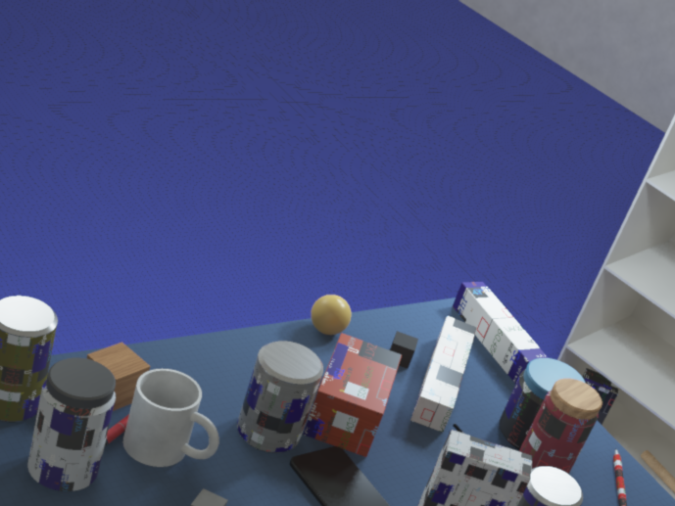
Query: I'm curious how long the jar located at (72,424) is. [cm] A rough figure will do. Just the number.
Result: 14
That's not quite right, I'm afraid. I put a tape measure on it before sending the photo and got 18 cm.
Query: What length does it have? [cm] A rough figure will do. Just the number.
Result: 18
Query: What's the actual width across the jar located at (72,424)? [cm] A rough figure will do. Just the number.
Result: 9
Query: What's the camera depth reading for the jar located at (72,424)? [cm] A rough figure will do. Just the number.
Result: 154
